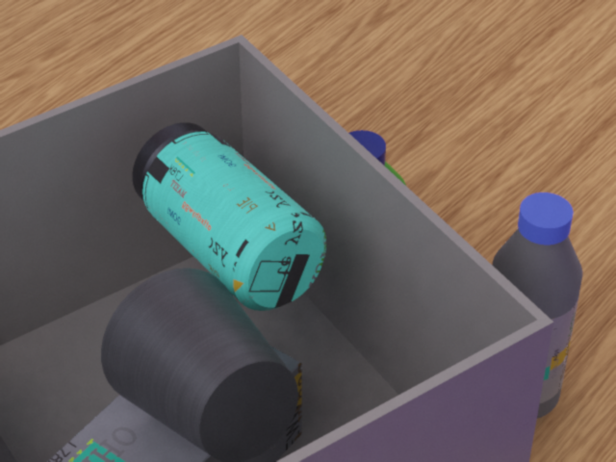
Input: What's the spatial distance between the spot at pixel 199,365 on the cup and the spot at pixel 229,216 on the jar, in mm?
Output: 105 mm
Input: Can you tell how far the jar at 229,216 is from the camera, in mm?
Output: 807 mm
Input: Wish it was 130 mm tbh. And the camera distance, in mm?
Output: 807 mm
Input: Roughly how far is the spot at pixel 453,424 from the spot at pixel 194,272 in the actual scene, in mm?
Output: 166 mm
